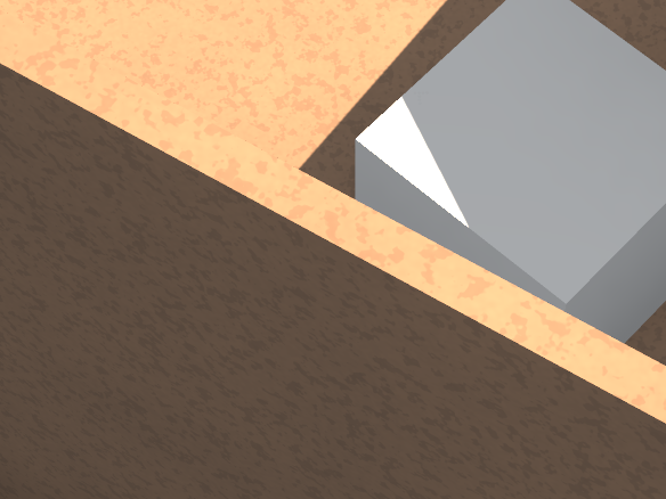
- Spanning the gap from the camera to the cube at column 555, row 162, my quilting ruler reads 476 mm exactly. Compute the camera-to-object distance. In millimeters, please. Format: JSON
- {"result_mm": 476}
